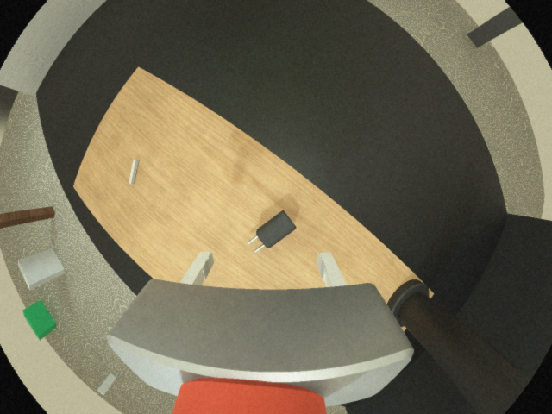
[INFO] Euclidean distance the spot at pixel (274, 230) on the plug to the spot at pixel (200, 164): 4.8 inches.
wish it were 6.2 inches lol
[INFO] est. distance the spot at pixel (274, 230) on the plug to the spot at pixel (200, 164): 4.8 inches.
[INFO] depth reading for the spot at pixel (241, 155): 8.8 inches.
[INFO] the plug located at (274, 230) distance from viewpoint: 8.1 inches.
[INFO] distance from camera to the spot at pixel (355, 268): 9.5 inches.
